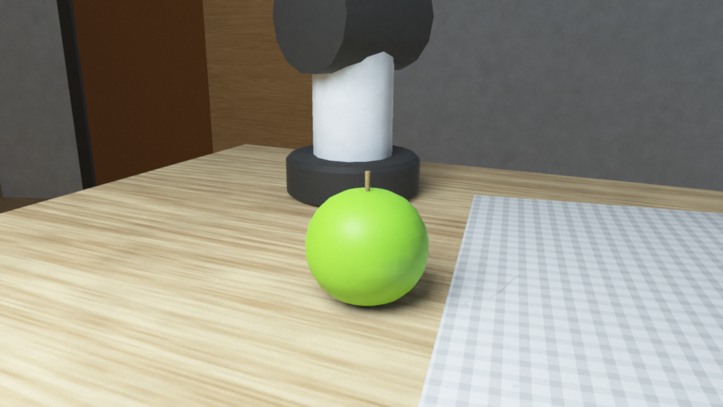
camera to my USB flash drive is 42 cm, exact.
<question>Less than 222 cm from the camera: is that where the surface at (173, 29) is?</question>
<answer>yes</answer>
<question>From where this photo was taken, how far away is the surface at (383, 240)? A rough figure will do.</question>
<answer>It's about 26 cm away.</answer>
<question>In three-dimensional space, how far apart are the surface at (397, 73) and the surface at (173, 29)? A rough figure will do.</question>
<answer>It's about 116 cm.</answer>
